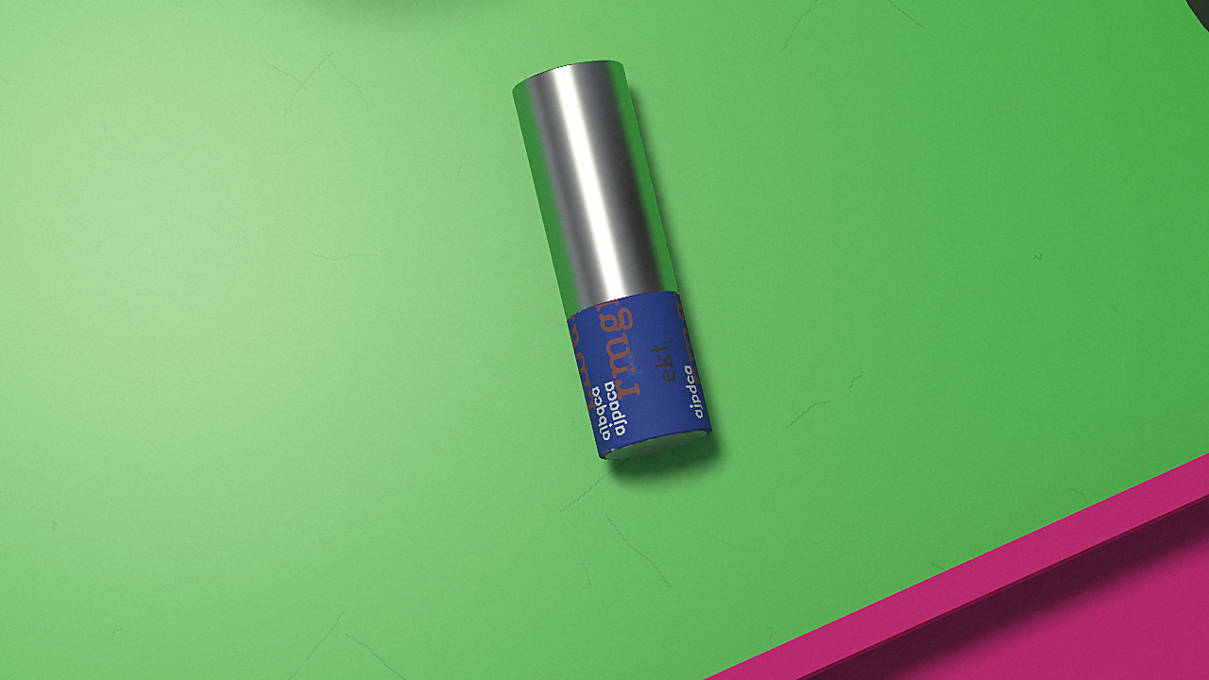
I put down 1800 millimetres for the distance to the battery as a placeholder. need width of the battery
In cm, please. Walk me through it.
Depth ≈ 62.6 cm
Edges: (555, 271), (666, 245)
Span in pixels = √((666 - 555)² + (271 - 245)²) = 114 px
Focal length ≈ 3470 px
Real span = depth · span in pixels / focal length = 62.6 · 114 / 3470 = 2.1 cm
